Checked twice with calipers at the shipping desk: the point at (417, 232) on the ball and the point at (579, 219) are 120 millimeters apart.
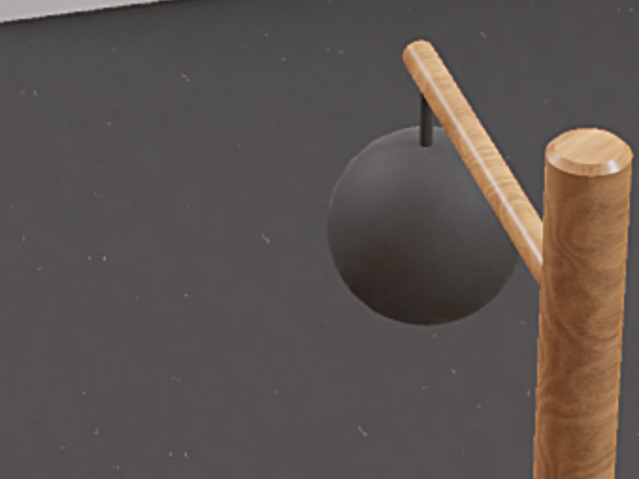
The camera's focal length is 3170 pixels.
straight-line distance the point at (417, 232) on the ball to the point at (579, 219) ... 120 millimeters.
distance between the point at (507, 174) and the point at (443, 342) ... 505 millimeters.
